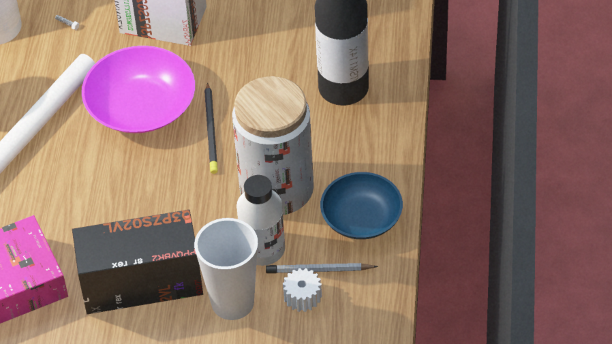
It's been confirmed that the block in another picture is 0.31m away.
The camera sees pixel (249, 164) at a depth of 2.18m.
